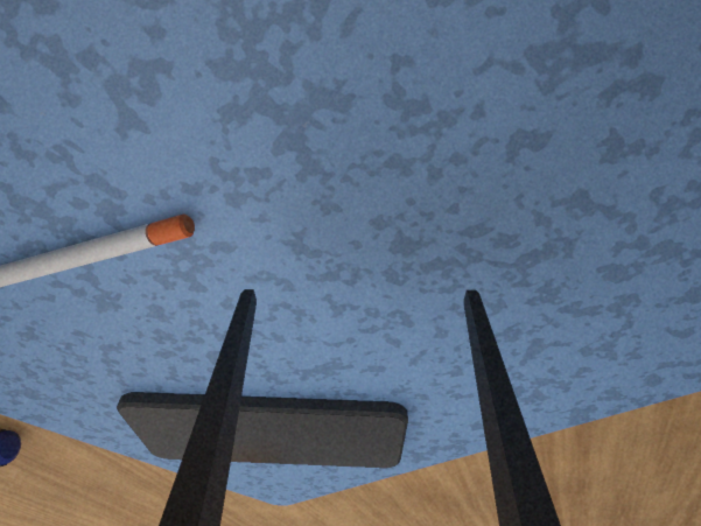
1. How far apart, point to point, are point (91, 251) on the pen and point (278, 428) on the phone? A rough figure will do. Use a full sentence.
Measured in 3D, the distance from point (91, 251) on the pen to point (278, 428) on the phone is 14 cm.
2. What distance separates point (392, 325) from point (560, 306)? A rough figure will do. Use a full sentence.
From point (392, 325) to point (560, 306) it is 7 cm.
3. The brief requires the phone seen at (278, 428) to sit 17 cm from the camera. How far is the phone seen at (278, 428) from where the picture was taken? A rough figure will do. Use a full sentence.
The z-distance from the camera to the phone seen at (278, 428) is 25 cm.
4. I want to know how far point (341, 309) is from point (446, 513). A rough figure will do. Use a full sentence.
Measured point to point, point (341, 309) and point (446, 513) are 27 cm apart.
